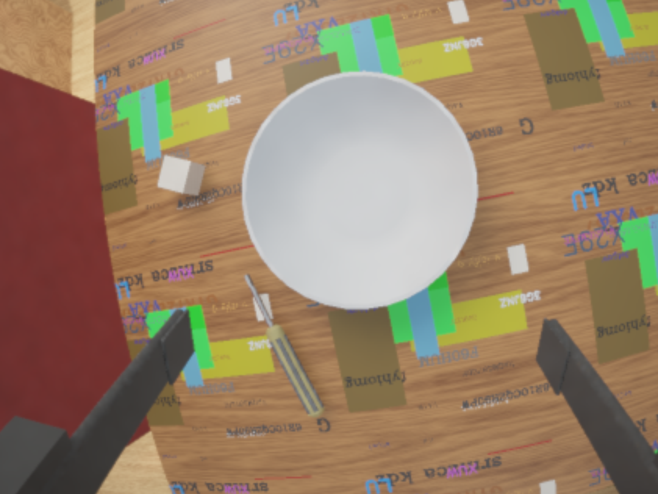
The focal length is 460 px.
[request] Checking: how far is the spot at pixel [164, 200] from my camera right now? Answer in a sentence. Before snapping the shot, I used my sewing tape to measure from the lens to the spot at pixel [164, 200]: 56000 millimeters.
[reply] Roughly 386 millimeters. The 56000 millimeters figure must have the wrong number or unit.
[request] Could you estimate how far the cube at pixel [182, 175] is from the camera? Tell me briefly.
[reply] 353 millimeters, roughly.
